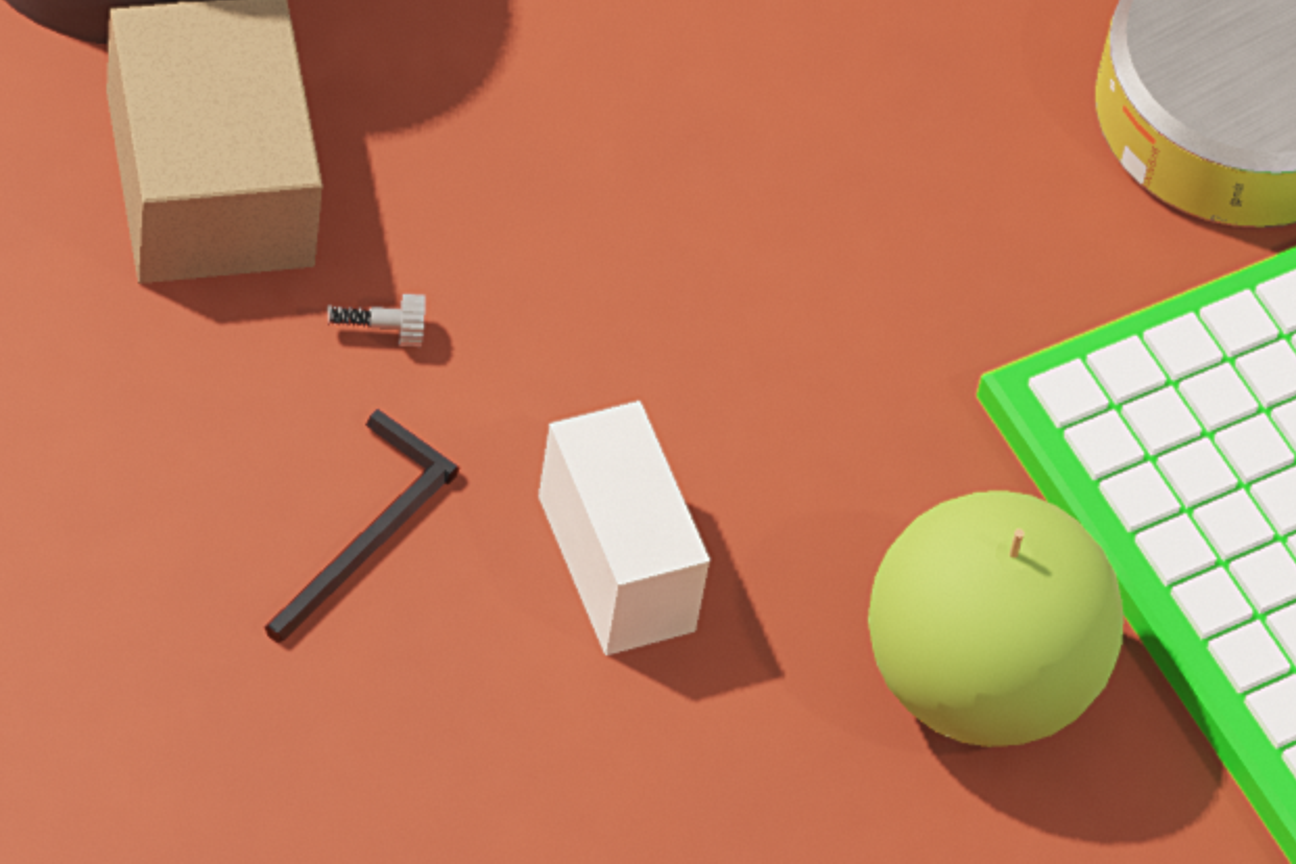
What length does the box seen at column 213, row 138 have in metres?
approx. 0.08 m
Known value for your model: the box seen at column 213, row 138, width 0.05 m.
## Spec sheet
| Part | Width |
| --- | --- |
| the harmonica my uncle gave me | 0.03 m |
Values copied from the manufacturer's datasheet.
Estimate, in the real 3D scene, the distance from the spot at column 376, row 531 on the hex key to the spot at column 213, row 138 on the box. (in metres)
approx. 0.11 m
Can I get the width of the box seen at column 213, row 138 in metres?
0.05 m
